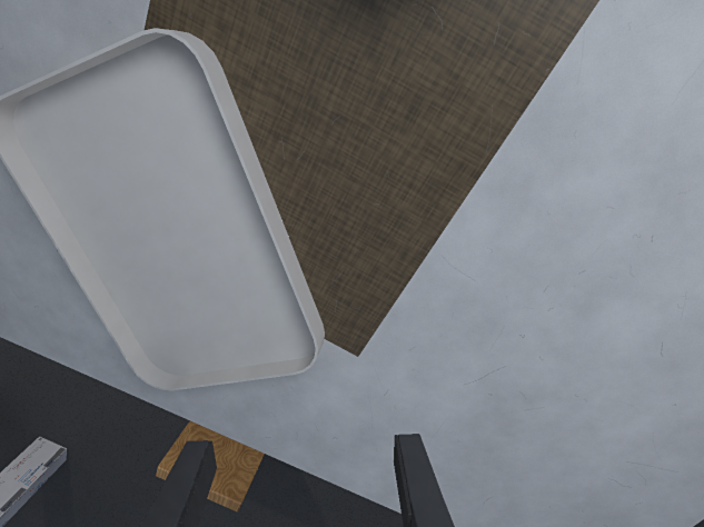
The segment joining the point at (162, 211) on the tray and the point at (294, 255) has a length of 126 mm.
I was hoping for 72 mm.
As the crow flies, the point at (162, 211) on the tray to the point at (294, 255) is 126 mm.
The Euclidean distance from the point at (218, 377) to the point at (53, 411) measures 2057 mm.
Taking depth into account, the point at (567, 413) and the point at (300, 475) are 1675 mm apart.
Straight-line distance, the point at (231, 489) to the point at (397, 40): 1526 mm.
